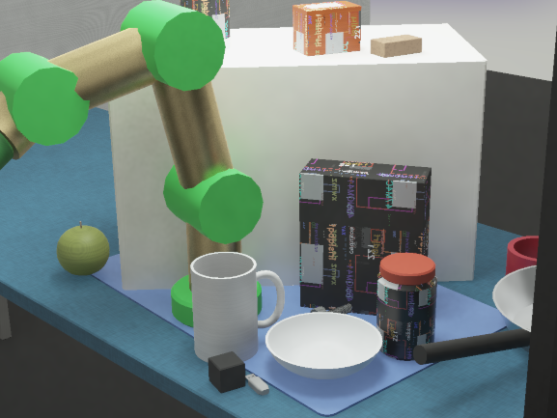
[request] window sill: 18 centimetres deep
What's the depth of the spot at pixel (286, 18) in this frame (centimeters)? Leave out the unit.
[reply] 560.2
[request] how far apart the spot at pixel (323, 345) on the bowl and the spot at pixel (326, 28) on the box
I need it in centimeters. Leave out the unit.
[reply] 42.6
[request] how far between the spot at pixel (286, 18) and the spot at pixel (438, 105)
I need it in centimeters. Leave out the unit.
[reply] 440.6
